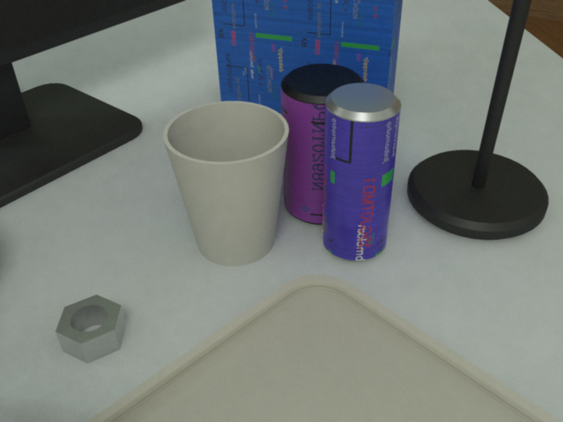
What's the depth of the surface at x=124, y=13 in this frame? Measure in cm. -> 67.4
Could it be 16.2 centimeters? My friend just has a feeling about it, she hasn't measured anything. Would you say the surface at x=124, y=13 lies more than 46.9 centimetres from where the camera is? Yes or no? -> Yes.
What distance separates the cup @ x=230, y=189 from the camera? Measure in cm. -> 43
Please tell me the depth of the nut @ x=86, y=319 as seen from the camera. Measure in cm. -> 43.7
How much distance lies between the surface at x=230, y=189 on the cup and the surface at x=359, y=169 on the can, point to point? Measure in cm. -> 9.1
